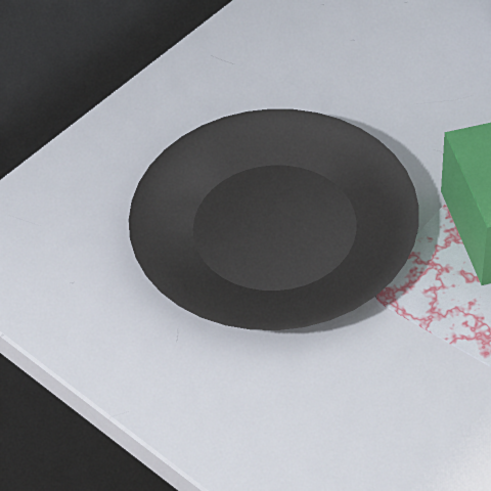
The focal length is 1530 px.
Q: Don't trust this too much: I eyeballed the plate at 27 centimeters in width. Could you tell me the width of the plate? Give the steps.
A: Depth ≈ 101.3 cm
Endpoints: (129, 219), (418, 219)
Span in pixels = 418 - 129 = 289 px
Physical span = depth · span in pixels / focal length = 101.3 · 289 / 1530 = 19.1 cm
